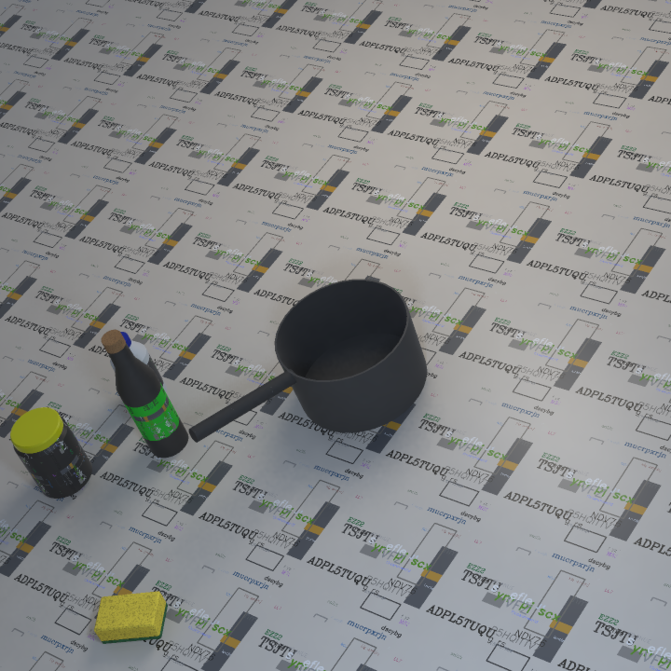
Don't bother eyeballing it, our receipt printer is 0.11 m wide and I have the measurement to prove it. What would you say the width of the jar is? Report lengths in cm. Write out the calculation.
Distance ≈ 245.8 cm
Edge pixels: (26, 468), (74, 437)
Size in the image = √((74 − 26)² + (468 − 437)²) = 57 px
Focal length ≈ 1700 px
Physical size = distance × size in the image ÷ focal length = 245.8 × 57 ÷ 1700 = 8.2 cm
